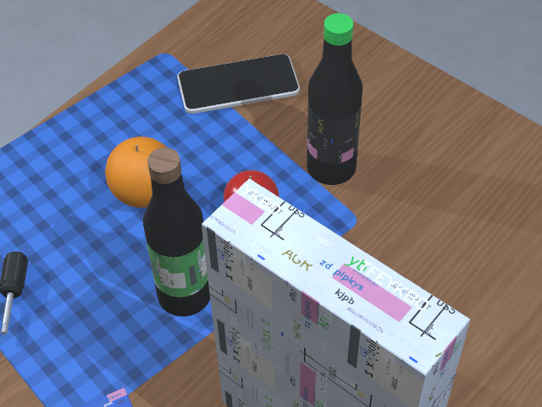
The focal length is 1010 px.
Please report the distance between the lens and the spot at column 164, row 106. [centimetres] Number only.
128.9

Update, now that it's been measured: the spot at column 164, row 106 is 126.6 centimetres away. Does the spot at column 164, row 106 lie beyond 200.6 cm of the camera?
no

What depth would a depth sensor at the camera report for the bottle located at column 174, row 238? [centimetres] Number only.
97.1

